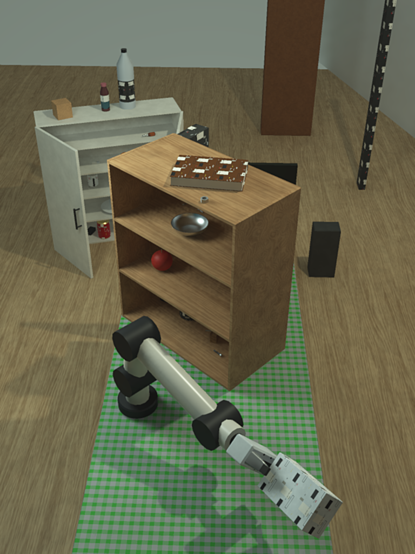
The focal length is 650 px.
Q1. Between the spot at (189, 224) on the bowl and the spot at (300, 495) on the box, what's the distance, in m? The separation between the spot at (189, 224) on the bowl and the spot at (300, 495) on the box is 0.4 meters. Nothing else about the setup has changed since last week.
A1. 0.4 meters

